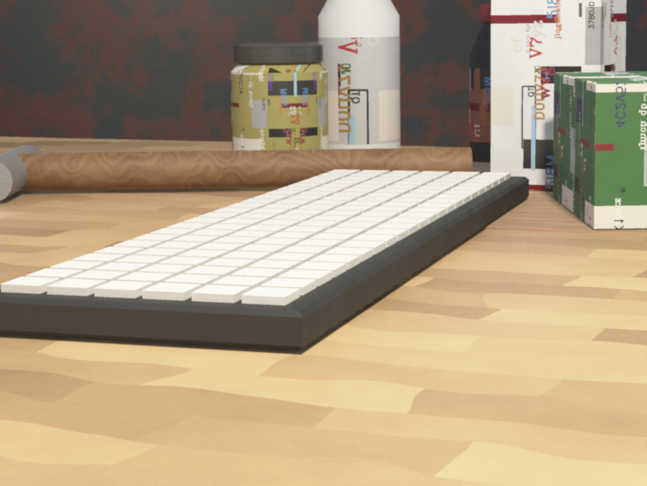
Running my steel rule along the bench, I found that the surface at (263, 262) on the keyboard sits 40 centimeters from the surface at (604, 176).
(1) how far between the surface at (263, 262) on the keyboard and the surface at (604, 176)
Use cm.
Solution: 40 centimeters.
